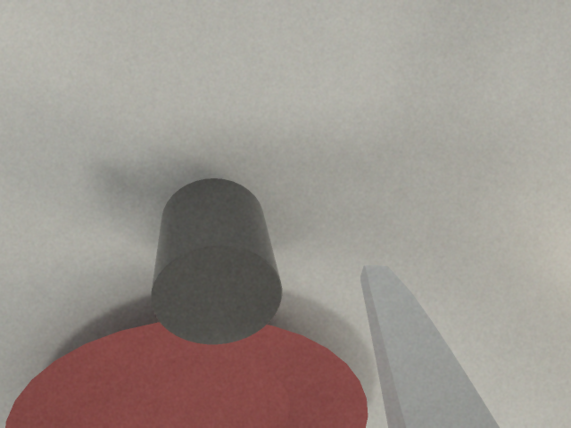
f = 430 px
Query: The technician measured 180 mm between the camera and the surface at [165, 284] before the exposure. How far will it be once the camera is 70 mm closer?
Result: 110 mm
